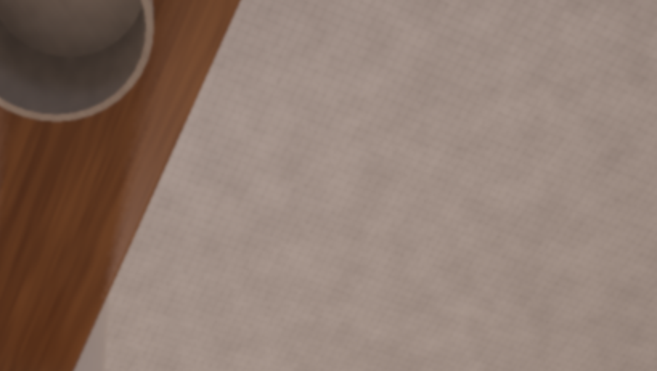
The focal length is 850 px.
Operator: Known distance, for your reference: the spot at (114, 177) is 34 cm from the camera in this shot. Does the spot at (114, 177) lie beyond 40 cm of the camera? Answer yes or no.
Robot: No
